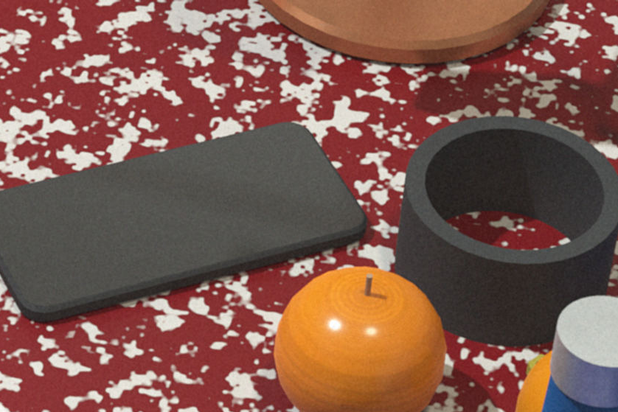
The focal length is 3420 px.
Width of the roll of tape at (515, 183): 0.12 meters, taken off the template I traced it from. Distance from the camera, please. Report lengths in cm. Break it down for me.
Actual span ≈ 12.0 cm (as stated)
Edges: (400, 210), (614, 251)
Span in the image = √((614 − 400)² + (251 − 210)²) = 218 px
Distance from the camera = focal length × actual span ÷ span in the image = 3420 × 12.0 ÷ 218 = 188.3 cm
